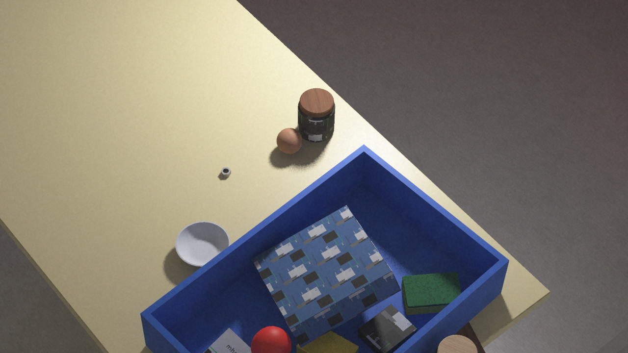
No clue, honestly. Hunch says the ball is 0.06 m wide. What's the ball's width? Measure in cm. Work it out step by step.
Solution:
Distance ~ 273.9 cm
Edge pixels: (276, 140), (301, 140)
Span in pixels = 301 - 276 = 25 px
Focal length ~ 1260 px
Actual span = distance * span in pixels / focal length = 273.9 * 25 / 1260 = 5.4 cm
